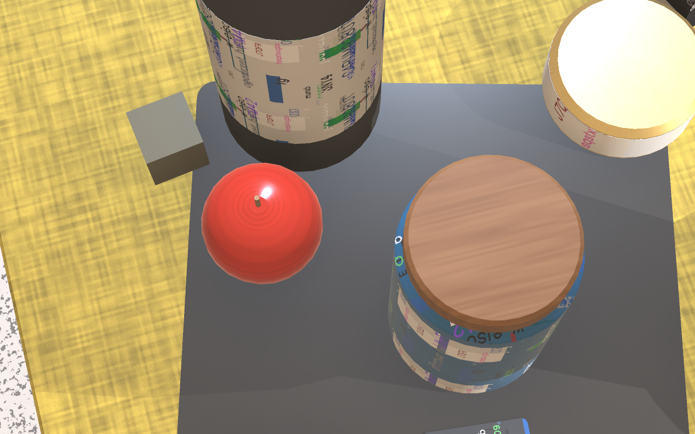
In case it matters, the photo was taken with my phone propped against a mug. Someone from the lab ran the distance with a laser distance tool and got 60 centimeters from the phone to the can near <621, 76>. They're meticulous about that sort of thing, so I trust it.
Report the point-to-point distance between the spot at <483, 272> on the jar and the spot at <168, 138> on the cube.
I get 19 centimeters.

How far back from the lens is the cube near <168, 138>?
It's 59 centimeters away.

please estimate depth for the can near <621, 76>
I'll go with the given 60 centimeters.

